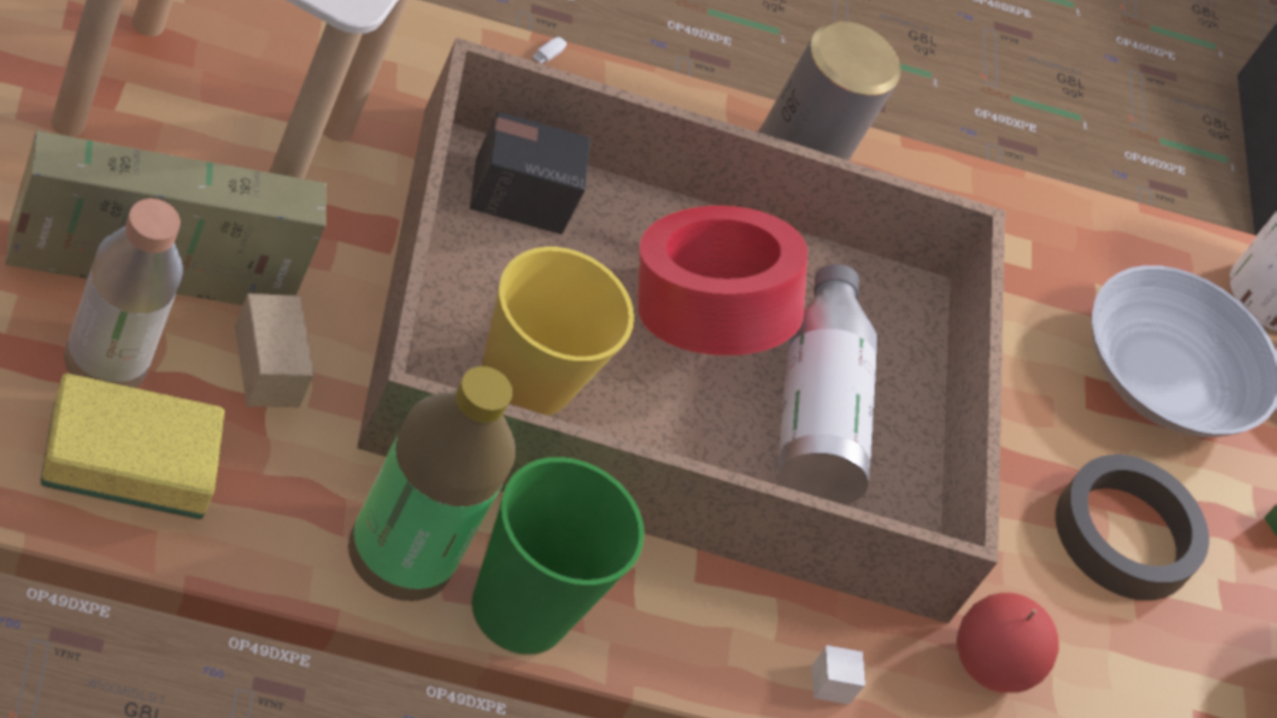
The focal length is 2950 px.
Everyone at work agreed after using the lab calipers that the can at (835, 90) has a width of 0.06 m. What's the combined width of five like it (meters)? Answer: It works out to 0.3 m.
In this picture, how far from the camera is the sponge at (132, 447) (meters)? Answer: That's 1.63 m.
